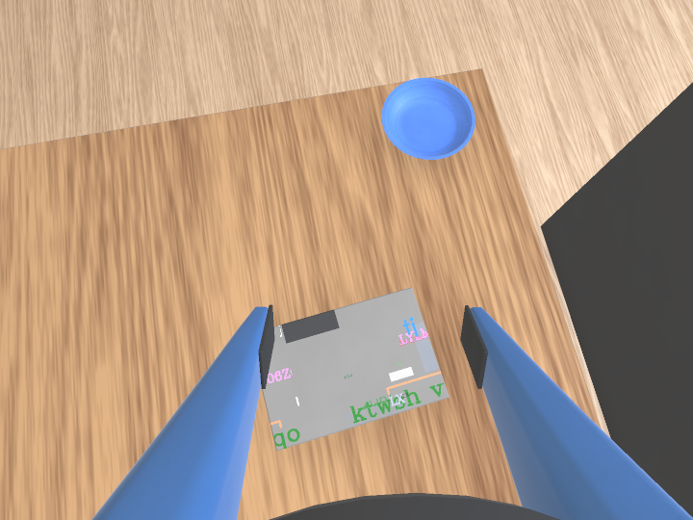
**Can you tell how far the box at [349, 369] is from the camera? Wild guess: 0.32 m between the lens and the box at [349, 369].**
The depth is 0.376 m.

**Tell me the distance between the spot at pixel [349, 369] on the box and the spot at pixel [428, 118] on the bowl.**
Estimated: 0.257 m.

